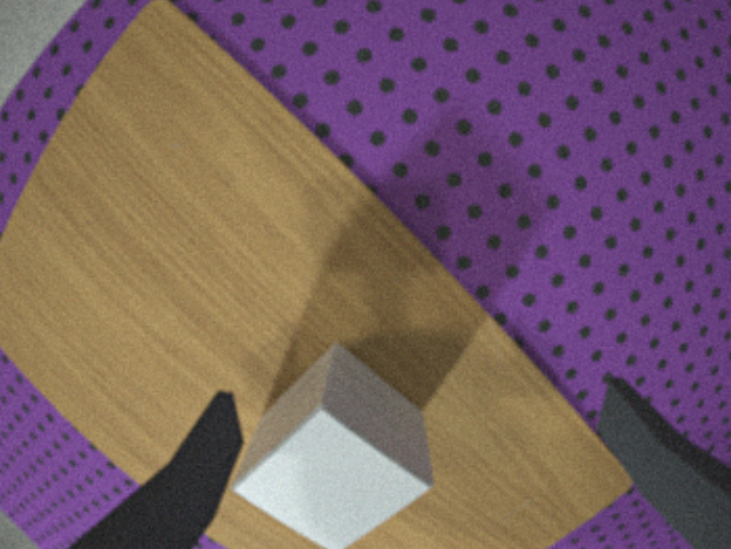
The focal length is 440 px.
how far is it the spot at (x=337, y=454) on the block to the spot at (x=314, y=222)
Around 8.4 cm, point to point.
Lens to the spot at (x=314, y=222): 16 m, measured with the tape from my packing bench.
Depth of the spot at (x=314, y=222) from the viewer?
That 16 m doesn't fit this picture. I'd estimate 16.4 cm.
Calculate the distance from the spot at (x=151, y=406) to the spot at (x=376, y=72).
About 17.9 cm, straight-line.
